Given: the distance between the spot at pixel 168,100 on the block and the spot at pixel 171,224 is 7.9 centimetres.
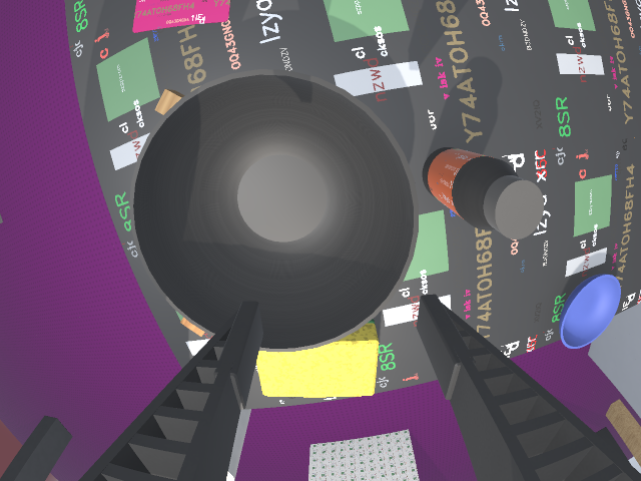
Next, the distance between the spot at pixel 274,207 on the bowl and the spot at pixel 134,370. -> 152 centimetres
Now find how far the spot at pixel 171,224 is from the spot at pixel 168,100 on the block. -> 7.9 centimetres
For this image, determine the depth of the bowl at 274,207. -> 21.1 centimetres
